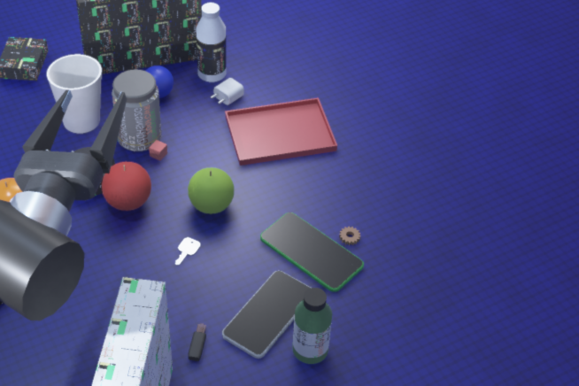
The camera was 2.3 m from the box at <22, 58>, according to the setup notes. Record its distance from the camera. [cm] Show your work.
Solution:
Depth = 230.0 cm (from the question)
No estimate is needed, so the answer is 230.0 cm.
